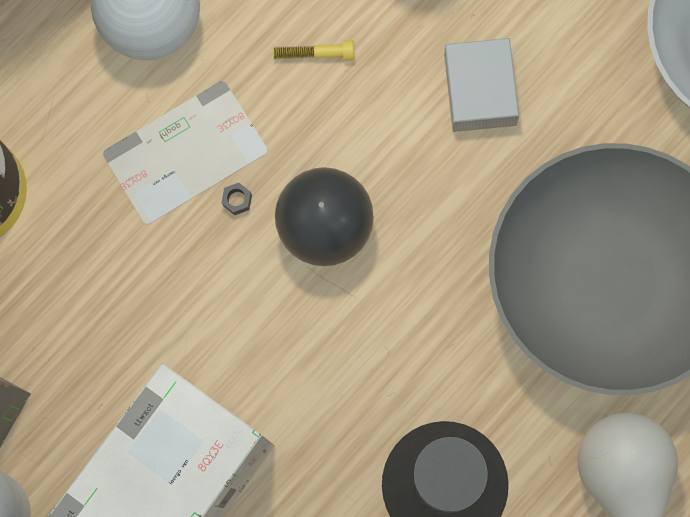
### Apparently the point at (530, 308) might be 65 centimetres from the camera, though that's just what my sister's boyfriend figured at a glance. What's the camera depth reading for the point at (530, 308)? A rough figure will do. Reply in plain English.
The distance from the camera to the point at (530, 308) is 80 centimetres.

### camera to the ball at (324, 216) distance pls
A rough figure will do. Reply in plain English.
In camera coordinates, the ball at (324, 216) has a depth of 77 centimetres.

